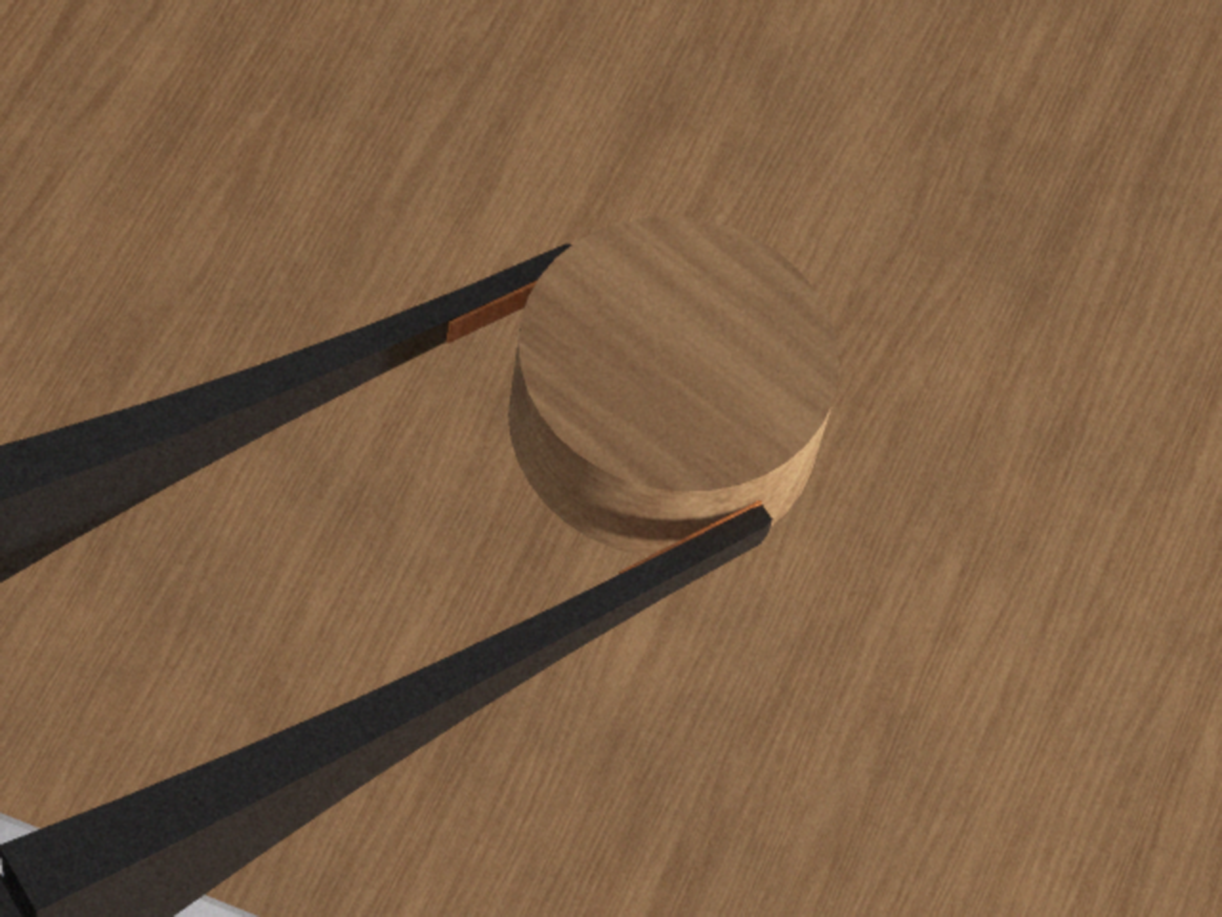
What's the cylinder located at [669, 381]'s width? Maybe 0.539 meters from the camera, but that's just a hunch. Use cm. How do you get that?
Depth ≈ 49.6 cm
Edges: (518, 349), (824, 425)
Size in the image = √((824 - 518)² + (425 - 349)²) = 315 px
Focal length ≈ 3410 px
True size = depth · size in the image / focal length = 49.6 · 315 / 3410 = 4.6 cm
